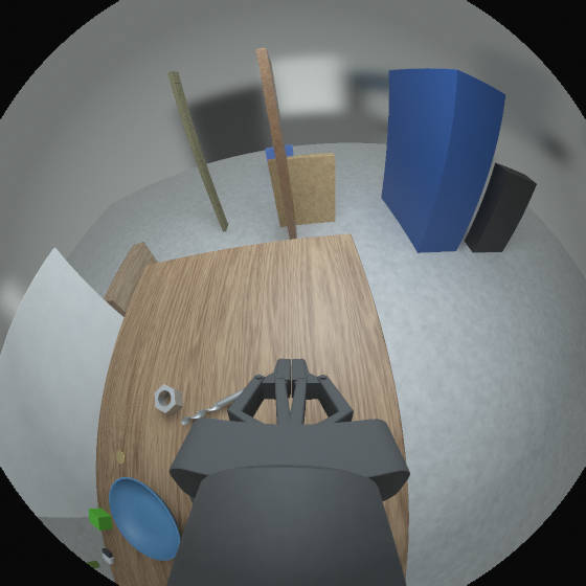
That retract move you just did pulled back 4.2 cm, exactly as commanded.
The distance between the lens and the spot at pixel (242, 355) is 28.9 cm.
